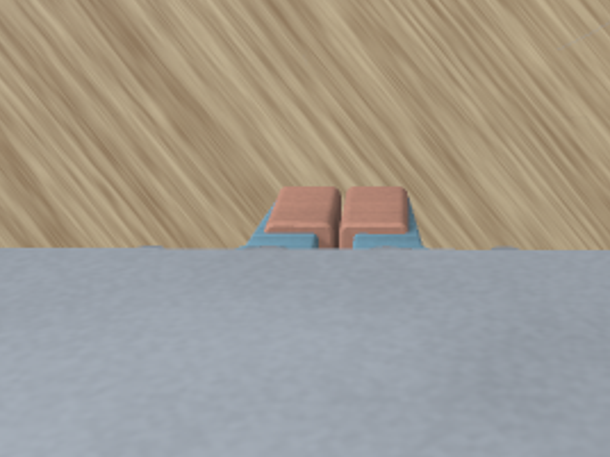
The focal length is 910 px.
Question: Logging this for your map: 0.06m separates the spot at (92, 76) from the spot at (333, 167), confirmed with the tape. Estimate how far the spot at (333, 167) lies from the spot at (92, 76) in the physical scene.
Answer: 0.06m.

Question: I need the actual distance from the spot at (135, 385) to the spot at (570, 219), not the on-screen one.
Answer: Approx. 0.162m.

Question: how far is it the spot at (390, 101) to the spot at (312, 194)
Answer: Approx. 0.067m.

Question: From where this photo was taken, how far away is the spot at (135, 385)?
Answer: Approx. 0.05m.

